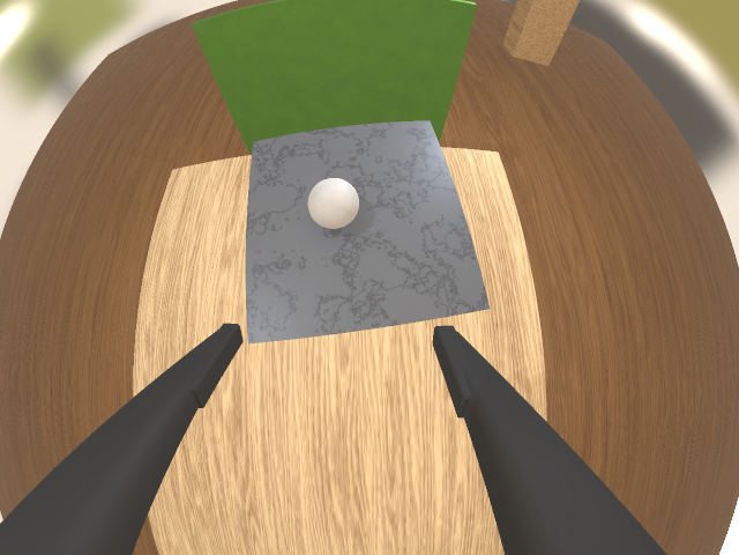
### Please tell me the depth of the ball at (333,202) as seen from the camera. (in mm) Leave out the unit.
369

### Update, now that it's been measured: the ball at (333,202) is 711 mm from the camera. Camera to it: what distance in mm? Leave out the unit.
711

